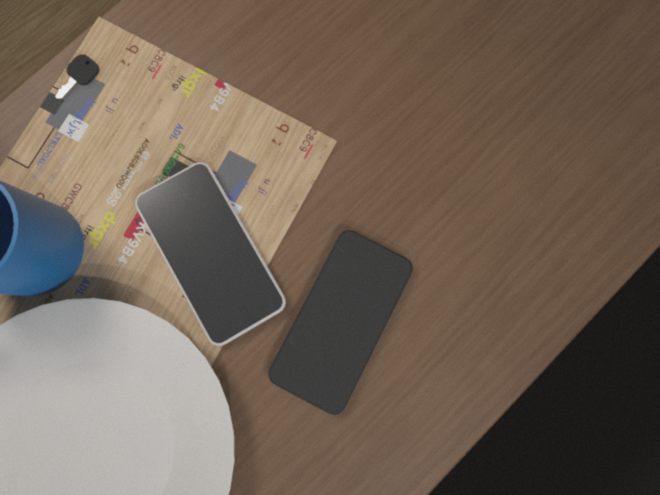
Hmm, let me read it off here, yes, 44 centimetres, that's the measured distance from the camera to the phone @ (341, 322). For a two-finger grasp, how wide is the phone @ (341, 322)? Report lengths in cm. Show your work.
Distance = 44.0 cm (from the question)
Endpoints: (304, 303), (377, 340)
Size in pixels = √((377 − 304)² + (340 − 303)²) = 82 px
Focal length ≈ 510 px
True size = distance × size in pixels / focal length = 44.0 × 82 / 510 = 7.1 cm
